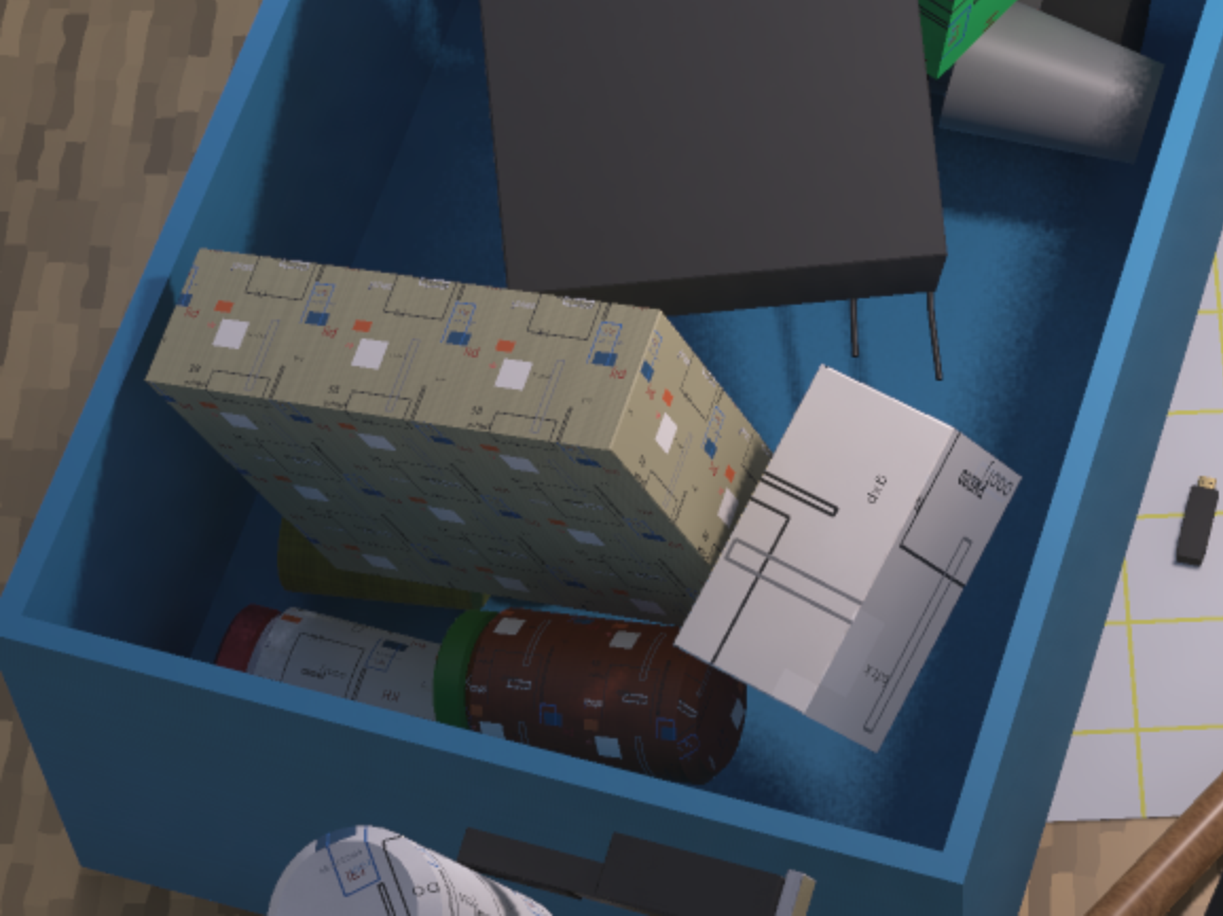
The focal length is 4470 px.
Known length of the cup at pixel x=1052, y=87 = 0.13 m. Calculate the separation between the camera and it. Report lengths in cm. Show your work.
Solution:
True size ≈ 13.0 cm (from the question)
Endpoints: (958, 58), (1150, 113)
Size in pixels = √((1150 - 958)² + (113 - 58)²) = 200 px
Distance = focal length · true size / size in pixels = 4470 · 13.0 / 200 = 290.6 cm
